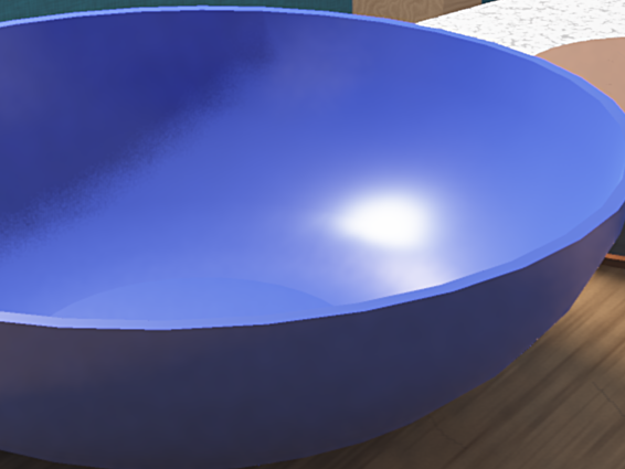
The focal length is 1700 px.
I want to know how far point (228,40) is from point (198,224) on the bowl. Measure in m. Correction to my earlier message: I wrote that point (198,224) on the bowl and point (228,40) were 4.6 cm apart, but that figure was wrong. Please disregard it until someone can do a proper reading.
0.047
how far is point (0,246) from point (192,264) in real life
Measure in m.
0.043
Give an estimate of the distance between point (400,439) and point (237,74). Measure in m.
0.122
